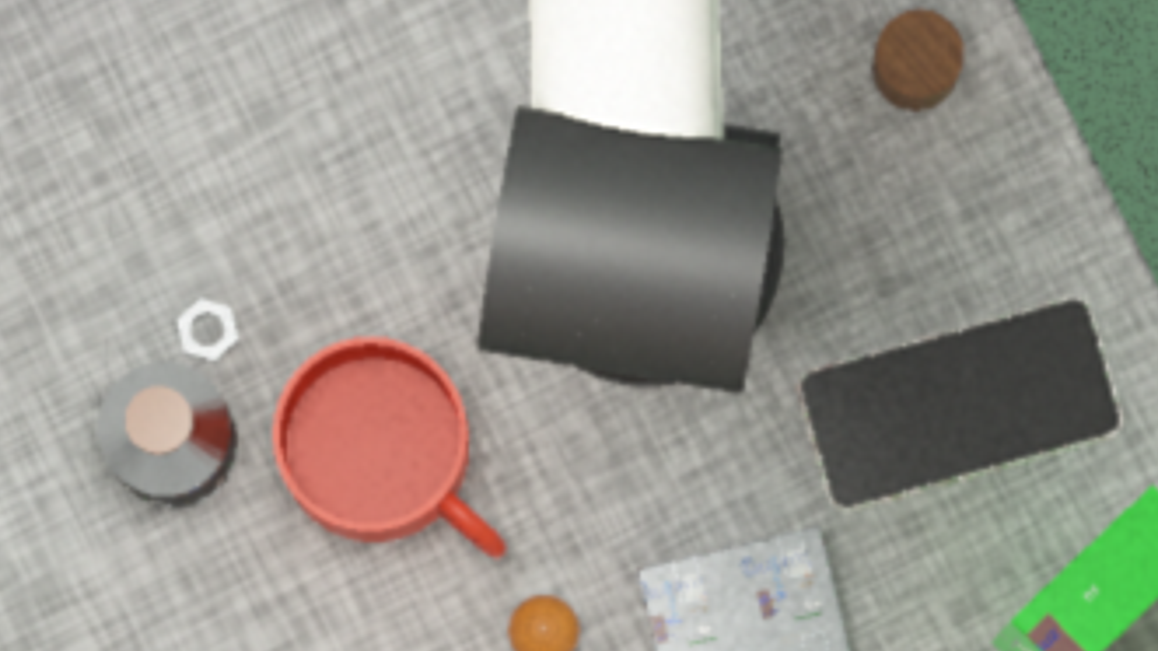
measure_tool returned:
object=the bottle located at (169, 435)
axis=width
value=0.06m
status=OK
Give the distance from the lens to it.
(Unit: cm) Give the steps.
Actual size = 6.0 cm (given)
Endpoints: (117, 383), (218, 484)
Size in pixels = sqrt((218 - 117)**2 + (484 - 383)**2) = 143 px
Focal length ~ 8190 px
Depth = focal length * actual size / size in pixels = 8190 * 6.0 / 143 = 343.6 cm
